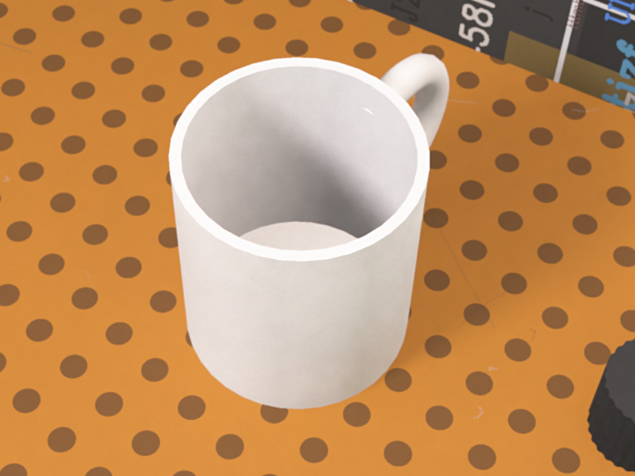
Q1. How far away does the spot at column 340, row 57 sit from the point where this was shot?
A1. About 0.477 m

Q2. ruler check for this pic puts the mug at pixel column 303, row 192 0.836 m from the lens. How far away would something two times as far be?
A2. 1.672 m

